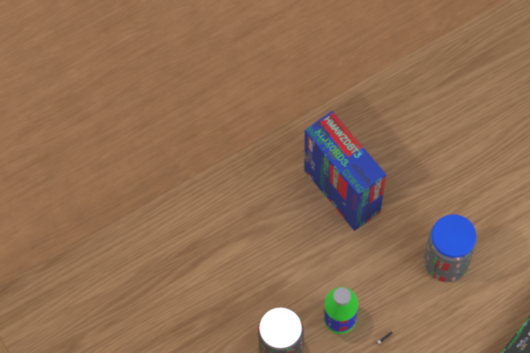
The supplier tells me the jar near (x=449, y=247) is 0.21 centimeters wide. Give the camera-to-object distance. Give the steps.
0.21 centimeters can't be right, so I'll go by the picture.
Physical size ~ 8.3 cm
Opposite edges: (428, 241), (472, 255)
Size in the image = sqrt((472 - 428)**2 + (255 - 241)**2) = 46 px
Focal length ~ 1420 px
Distance from the camera = focal length * physical size / size in the image = 1420 * 8.3 / 46 = 256.2 cm
